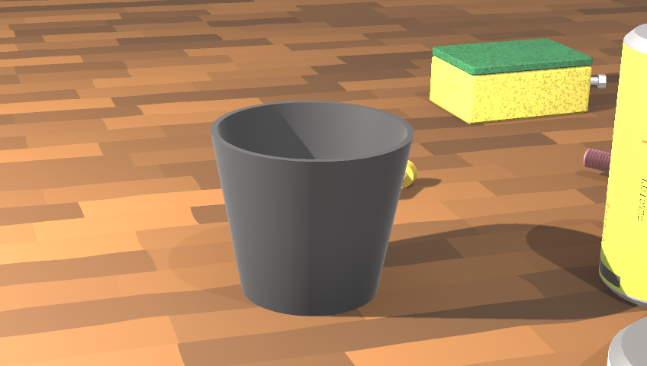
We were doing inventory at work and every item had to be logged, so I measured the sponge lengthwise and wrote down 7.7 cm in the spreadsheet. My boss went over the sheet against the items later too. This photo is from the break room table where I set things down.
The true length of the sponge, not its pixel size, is 7.7 cm.
